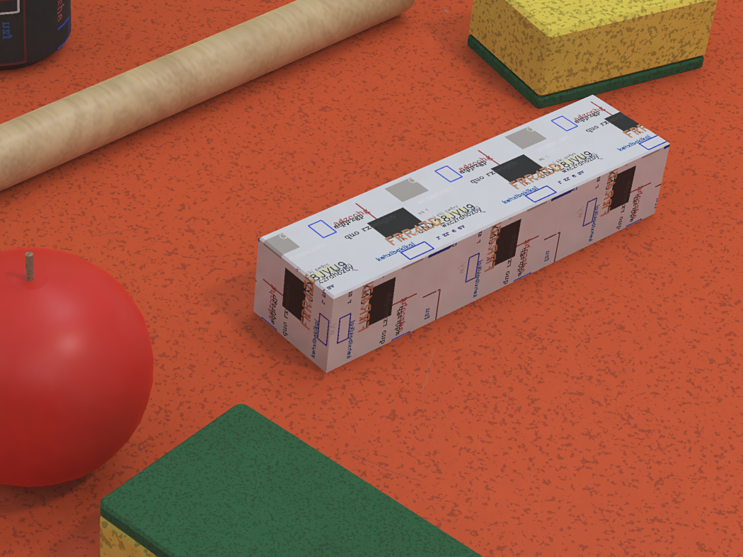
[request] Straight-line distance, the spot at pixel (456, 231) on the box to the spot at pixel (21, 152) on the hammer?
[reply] 18.2 centimeters
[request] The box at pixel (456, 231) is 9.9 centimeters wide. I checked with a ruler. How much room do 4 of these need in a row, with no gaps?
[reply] 39.6 centimeters
